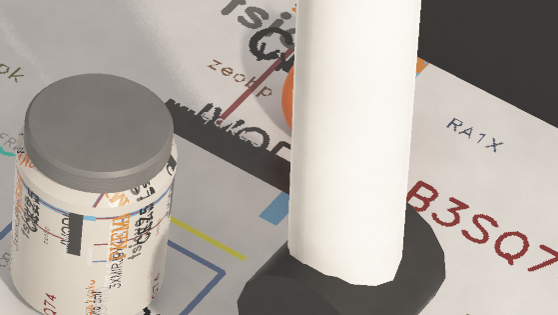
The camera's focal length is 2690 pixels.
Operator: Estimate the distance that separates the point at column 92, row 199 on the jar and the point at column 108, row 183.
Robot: 1.3 centimetres
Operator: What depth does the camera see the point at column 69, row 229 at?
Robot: 136 centimetres
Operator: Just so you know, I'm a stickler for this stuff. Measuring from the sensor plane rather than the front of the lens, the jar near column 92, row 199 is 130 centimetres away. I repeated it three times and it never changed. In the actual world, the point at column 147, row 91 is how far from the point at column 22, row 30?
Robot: 20.4 centimetres
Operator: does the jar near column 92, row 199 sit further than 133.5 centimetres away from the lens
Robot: no
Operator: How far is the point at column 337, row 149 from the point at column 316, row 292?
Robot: 7.9 centimetres
